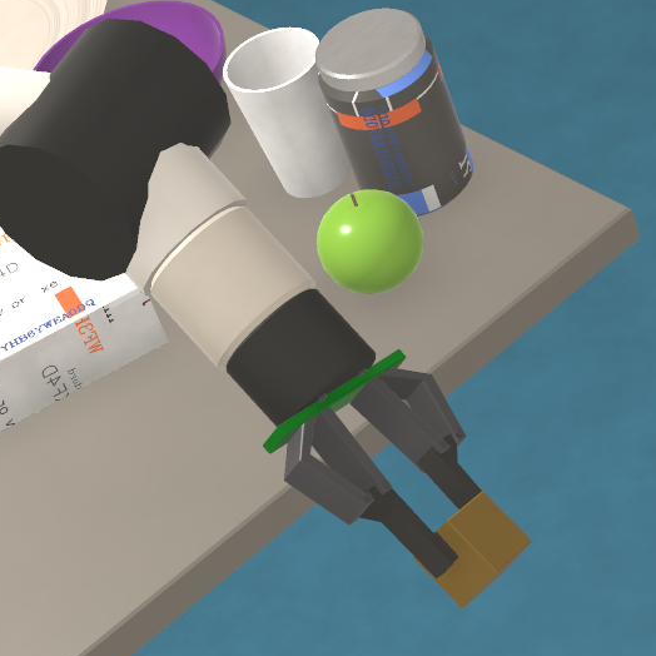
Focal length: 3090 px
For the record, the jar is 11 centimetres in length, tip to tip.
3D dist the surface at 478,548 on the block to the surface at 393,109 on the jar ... 49 centimetres.
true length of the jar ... 11 centimetres.
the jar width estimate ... 6 centimetres.
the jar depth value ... 156 centimetres.
